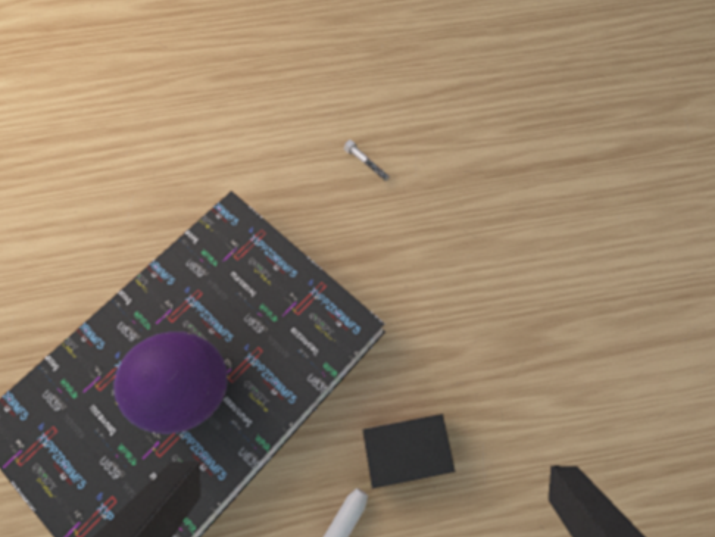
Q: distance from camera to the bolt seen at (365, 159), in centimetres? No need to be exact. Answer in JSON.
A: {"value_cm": 34}
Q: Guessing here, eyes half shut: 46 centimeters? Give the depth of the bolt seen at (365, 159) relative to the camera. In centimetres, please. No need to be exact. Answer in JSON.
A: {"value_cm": 34}
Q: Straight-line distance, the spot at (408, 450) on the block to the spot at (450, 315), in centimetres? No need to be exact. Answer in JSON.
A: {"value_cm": 10}
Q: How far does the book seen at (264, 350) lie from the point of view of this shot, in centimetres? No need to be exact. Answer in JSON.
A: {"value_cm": 27}
